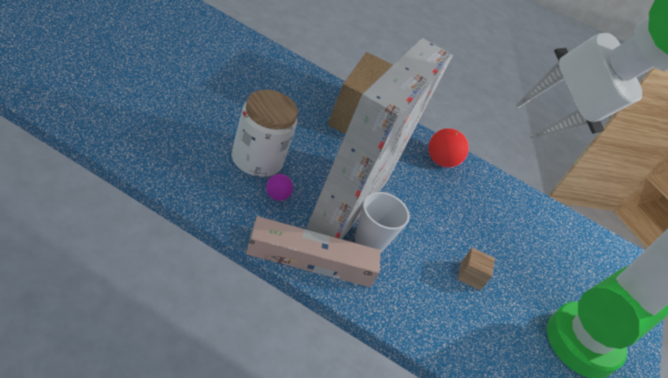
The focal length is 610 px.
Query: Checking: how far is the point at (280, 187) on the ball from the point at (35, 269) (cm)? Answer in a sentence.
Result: The segment joining the point at (280, 187) on the ball and the point at (35, 269) has a length of 97.3 centimetres.
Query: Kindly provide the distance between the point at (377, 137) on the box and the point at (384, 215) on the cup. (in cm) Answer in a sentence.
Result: The 3D distance between the point at (377, 137) on the box and the point at (384, 215) on the cup comes to 21.7 centimetres.
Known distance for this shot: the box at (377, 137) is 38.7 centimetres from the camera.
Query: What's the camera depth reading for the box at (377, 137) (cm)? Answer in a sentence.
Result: Along the camera's viewing axis, the box at (377, 137) is 38.7 centimetres out.
